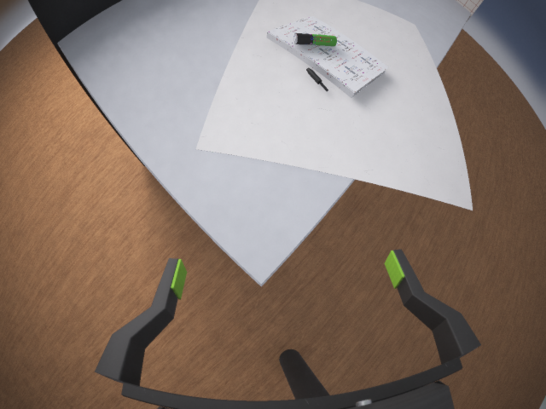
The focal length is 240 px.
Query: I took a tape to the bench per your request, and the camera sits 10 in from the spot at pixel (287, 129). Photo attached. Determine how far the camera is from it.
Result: 10 in.
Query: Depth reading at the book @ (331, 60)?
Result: Roughly 11.2 in.
